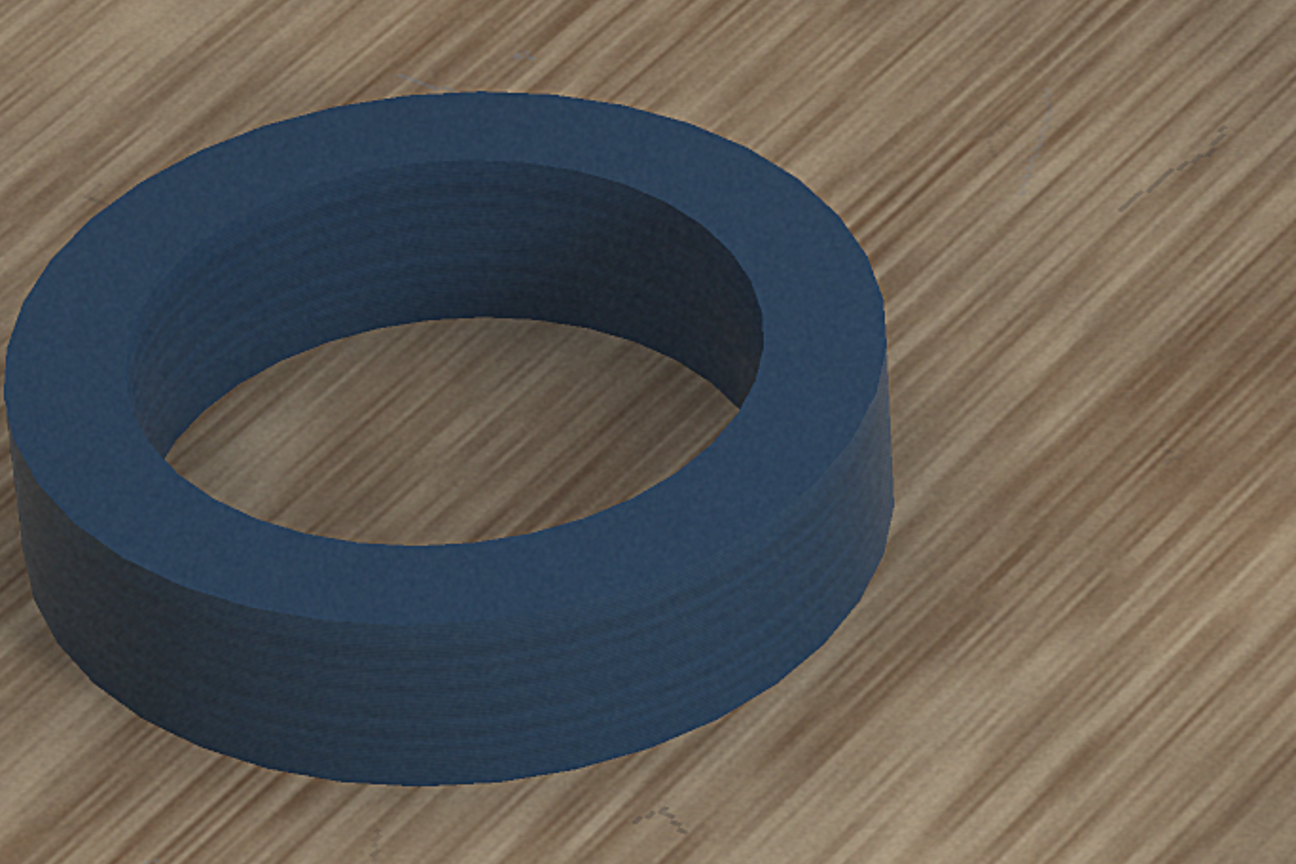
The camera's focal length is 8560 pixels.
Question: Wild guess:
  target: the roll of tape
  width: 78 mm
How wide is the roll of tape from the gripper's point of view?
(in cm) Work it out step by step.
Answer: Depth ≈ 100.4 cm
Opposite edges: (14, 464), (889, 413)
Size in the image = √((889 − 14)² + (464 − 413)²) = 876 px
Real size = depth × size in the image ÷ focal length = 100.4 × 876 ÷ 8560 = 10.3 cm
